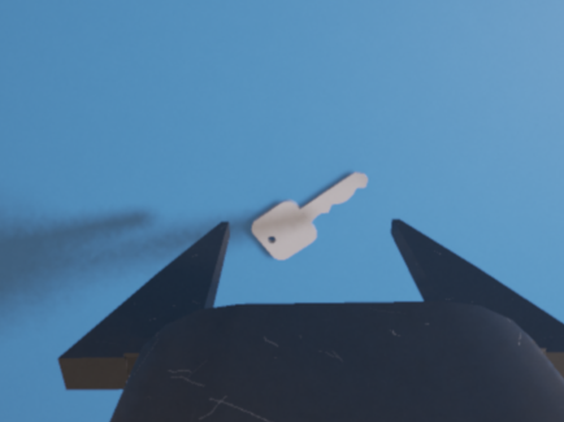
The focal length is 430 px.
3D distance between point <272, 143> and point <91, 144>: 78 mm
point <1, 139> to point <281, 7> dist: 132 mm
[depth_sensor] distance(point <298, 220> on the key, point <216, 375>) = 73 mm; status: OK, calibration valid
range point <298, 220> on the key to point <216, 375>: 73 mm
